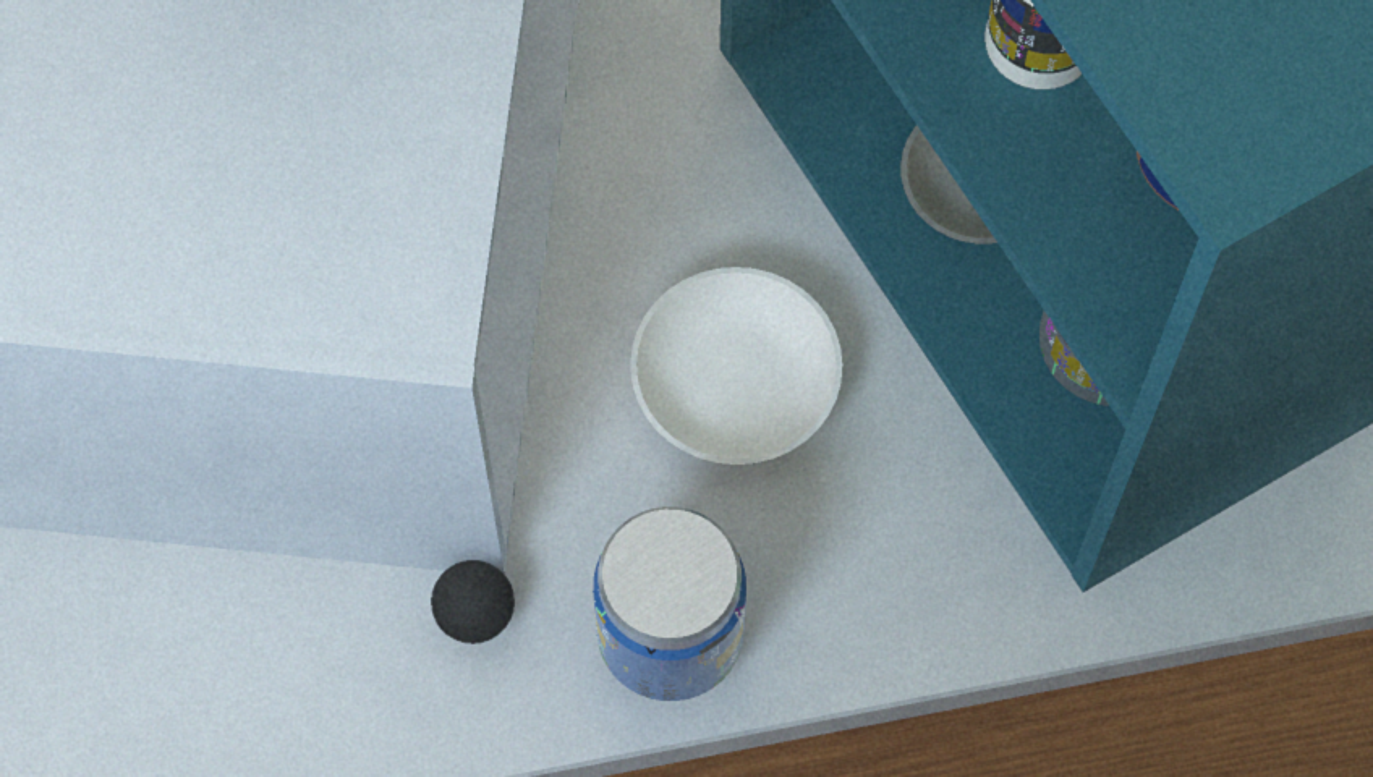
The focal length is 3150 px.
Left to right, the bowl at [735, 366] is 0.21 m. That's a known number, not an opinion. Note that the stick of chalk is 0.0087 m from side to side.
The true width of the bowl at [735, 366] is 0.21 m.
